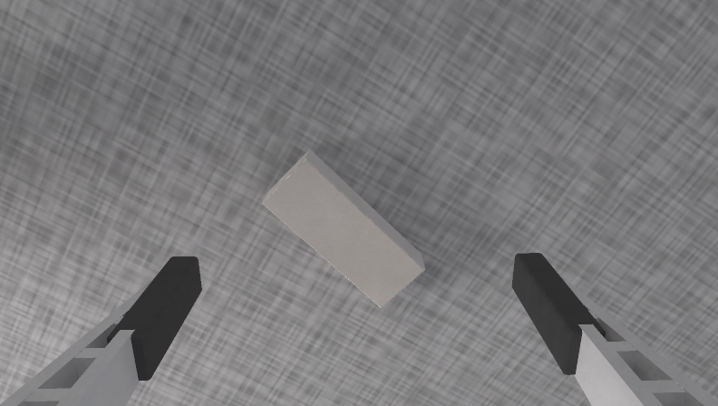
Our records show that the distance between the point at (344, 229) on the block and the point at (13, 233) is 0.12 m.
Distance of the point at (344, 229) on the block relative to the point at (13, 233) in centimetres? 12
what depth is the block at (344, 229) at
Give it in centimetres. 16.5
